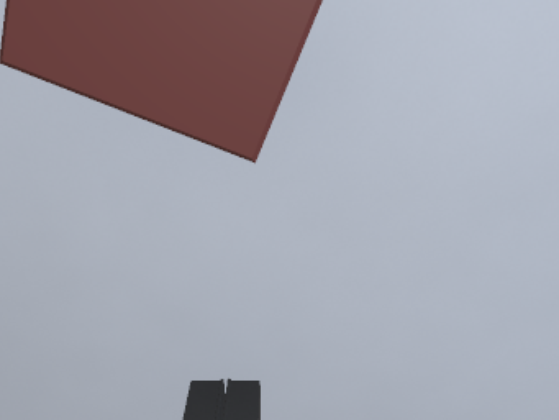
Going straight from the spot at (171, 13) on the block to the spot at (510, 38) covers 6.8 centimeters.
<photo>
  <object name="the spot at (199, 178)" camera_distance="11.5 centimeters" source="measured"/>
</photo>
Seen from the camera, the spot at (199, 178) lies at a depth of 11.5 centimeters.
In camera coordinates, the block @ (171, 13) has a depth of 7.6 centimeters.
